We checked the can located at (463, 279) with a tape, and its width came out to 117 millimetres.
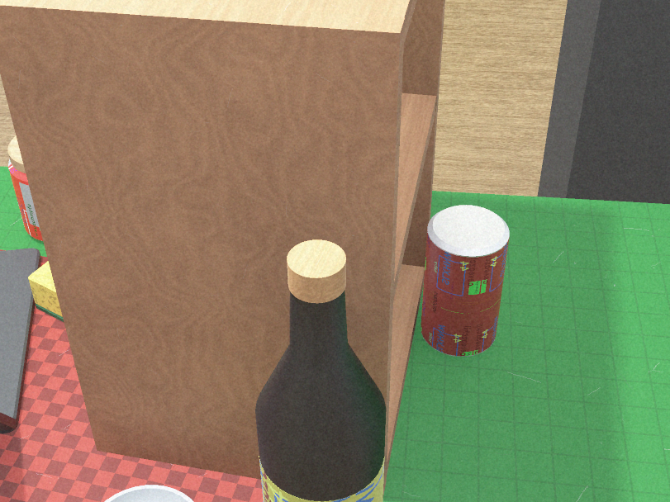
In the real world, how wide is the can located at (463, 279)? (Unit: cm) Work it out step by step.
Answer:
Physical span ~ 11.7 cm (your figure)
So the width is 11.7 cm.
